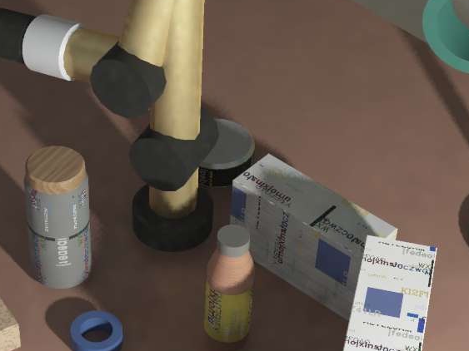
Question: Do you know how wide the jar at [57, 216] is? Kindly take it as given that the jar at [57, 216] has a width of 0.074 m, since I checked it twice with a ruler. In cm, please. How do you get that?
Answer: Physical span ≈ 7.4 cm (given)
There's nothing to calculate: the width is 7.4 cm.
